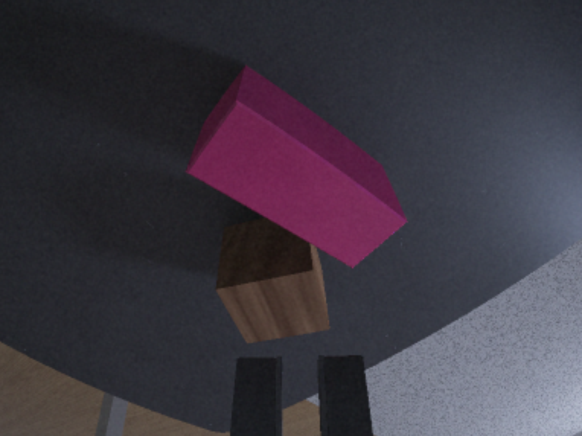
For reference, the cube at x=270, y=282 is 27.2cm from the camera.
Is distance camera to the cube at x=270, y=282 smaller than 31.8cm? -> Yes.
